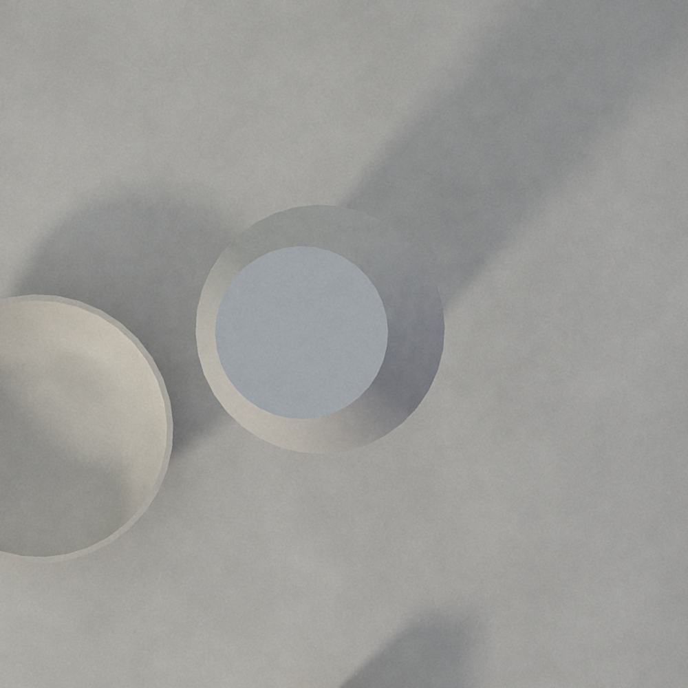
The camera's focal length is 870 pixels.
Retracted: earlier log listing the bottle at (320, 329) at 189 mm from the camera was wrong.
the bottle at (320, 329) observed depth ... 152 mm
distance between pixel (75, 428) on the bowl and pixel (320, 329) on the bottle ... 330 mm
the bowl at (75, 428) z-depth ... 450 mm
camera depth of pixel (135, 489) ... 437 mm
